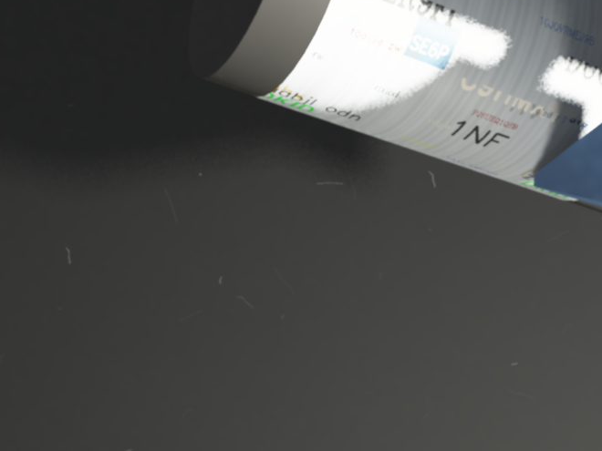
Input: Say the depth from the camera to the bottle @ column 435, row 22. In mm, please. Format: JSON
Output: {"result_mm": 288}
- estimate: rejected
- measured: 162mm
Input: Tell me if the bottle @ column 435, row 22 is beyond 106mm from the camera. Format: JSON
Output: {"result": true}
